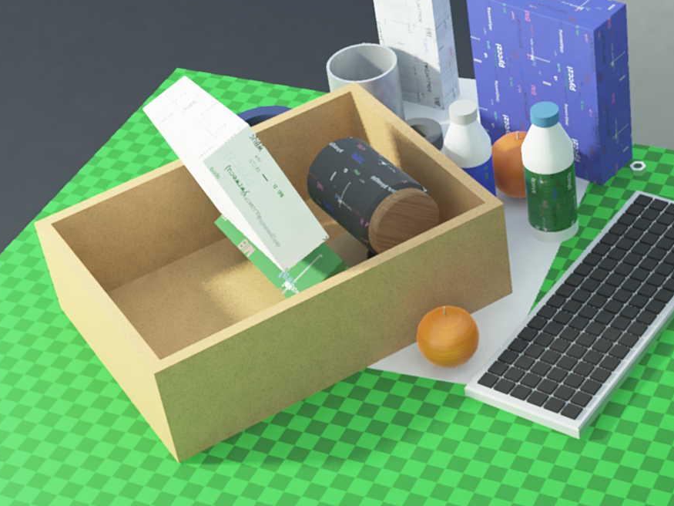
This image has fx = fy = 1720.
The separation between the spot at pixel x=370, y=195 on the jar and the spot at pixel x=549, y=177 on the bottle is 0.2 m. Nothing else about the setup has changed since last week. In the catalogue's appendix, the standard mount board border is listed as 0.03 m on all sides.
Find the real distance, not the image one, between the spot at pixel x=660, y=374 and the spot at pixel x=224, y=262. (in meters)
0.52

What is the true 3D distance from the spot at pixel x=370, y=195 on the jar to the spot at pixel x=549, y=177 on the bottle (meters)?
0.2

